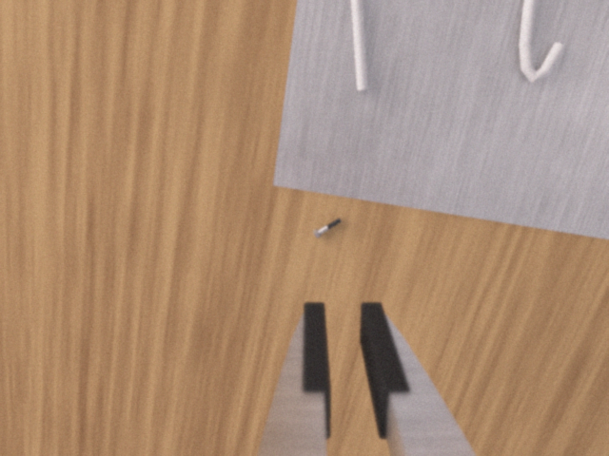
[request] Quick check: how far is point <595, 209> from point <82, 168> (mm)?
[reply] 277 millimetres
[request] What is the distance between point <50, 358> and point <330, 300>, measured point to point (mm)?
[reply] 186 millimetres
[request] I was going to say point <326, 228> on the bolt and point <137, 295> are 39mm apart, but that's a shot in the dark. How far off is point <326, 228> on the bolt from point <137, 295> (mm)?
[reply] 123 millimetres
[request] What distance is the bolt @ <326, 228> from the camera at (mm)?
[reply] 235 millimetres
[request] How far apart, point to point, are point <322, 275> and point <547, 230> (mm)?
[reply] 125 millimetres
